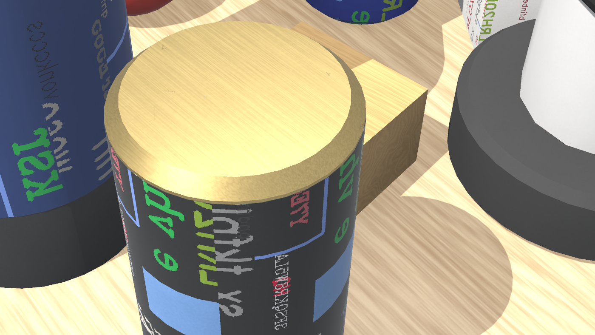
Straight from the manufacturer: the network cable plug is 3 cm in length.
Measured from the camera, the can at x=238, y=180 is 20.5 cm away.
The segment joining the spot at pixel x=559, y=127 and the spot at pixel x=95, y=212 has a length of 17.3 cm.
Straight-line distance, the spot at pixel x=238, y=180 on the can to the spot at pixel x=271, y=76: 3.6 cm.
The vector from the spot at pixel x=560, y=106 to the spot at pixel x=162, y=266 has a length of 17.2 cm.
